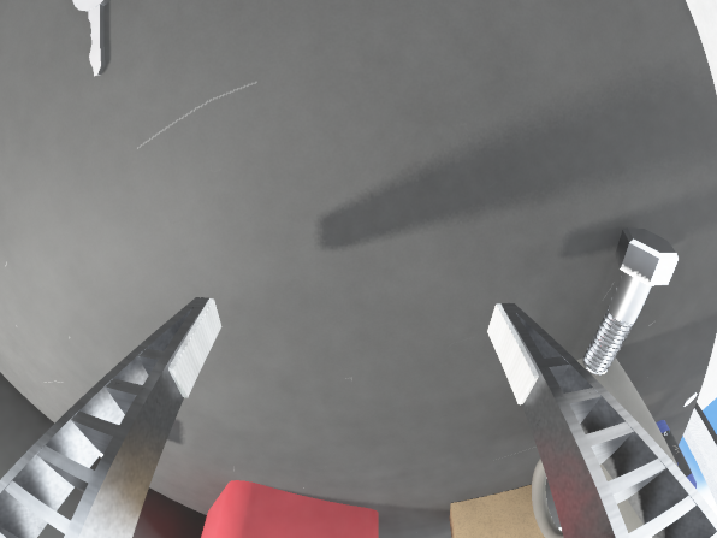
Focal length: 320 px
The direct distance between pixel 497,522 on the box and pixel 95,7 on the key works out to 43.5 centimetres.
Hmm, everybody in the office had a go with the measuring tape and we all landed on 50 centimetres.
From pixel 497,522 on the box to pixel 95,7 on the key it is 50 centimetres.
